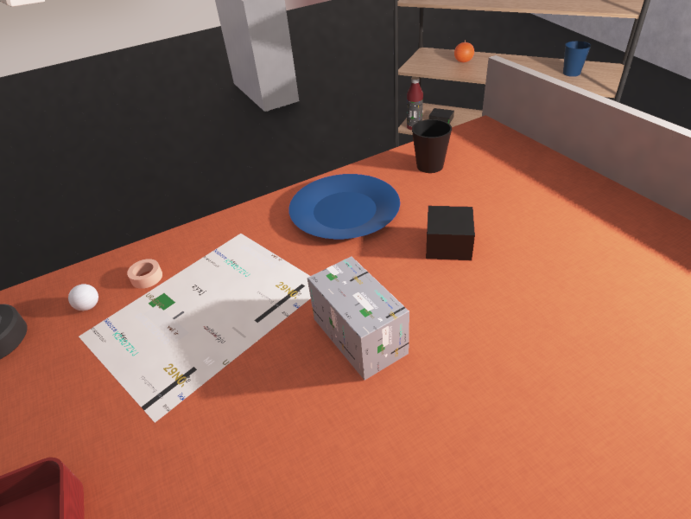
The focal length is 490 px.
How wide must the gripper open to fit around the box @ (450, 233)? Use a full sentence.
The physical width of the box @ (450, 233) comes out to 0.07m.

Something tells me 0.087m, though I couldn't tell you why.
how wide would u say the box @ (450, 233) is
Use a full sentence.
The width of the box @ (450, 233) is 0.07m.

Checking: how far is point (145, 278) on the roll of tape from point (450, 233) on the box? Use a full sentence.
A straight line from point (145, 278) on the roll of tape to point (450, 233) on the box would be 0.473m long.

